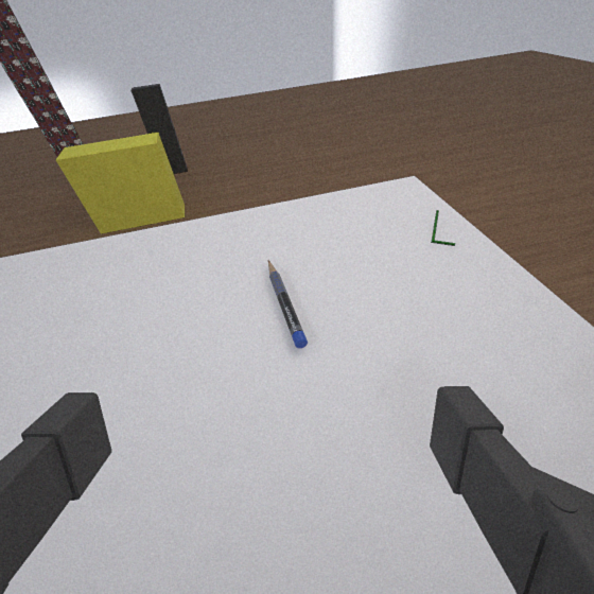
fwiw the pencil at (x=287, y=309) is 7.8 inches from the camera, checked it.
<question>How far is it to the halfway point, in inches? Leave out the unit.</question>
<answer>3.9</answer>
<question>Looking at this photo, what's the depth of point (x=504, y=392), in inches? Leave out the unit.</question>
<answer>6.2</answer>
